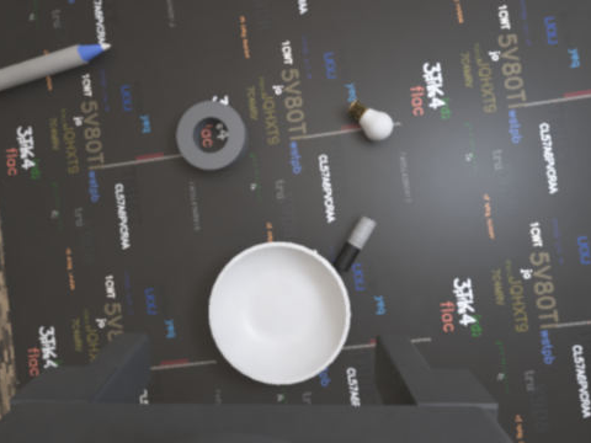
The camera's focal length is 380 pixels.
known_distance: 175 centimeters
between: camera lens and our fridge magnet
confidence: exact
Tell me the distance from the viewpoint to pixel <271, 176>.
Roughly 34.4 centimeters
